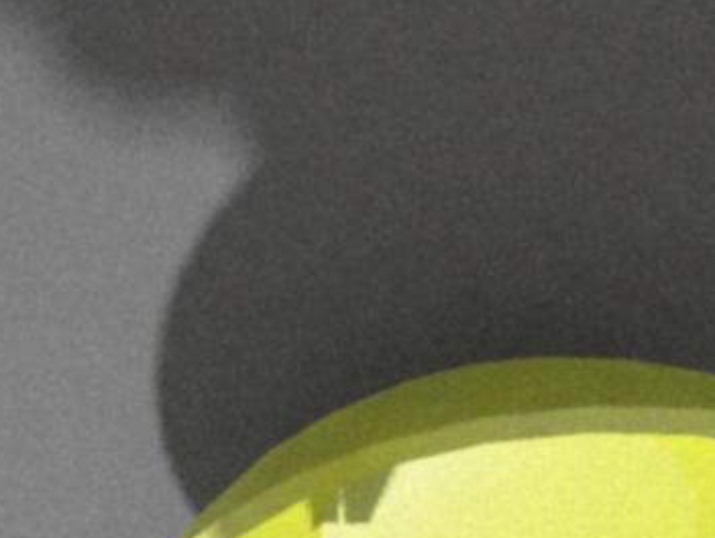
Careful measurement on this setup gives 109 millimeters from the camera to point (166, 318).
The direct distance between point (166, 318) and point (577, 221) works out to 53 millimeters.
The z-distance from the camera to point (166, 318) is 109 millimeters.
